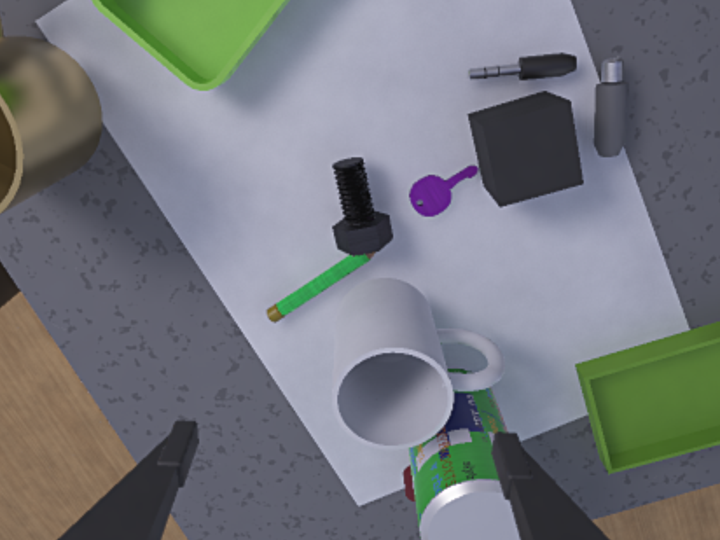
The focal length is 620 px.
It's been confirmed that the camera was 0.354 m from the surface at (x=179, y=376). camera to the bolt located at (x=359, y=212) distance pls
0.297 m

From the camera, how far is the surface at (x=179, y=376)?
0.354 m

